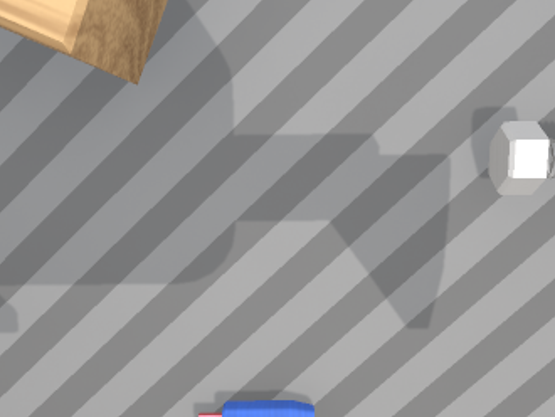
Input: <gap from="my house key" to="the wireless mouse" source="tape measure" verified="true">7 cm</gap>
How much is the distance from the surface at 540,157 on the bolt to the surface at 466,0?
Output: About 4 cm.
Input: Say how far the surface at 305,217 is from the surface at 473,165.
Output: About 5 cm.
